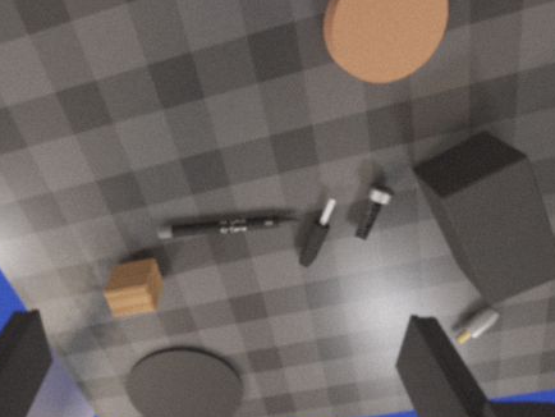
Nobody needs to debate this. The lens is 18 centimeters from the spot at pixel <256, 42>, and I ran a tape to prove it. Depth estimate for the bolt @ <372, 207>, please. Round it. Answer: The depth of the bolt @ <372, 207> is 21 centimeters.
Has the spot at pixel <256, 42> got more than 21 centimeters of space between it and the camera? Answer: Nope
